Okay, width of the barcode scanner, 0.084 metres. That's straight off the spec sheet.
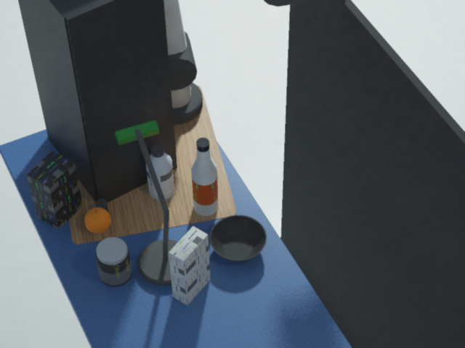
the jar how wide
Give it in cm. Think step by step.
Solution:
Distance from the camera: about 233.5 cm
Opposite edges: (97, 264), (129, 259)
Size in the image = sqrt((129 - 97)^2 + (264 - 259)^2) = 32 px
Focal length: about 1050 px
Physical size = distance from the camera * size in the image / focal length = 233.5 * 32 / 1050 = 7.1 cm
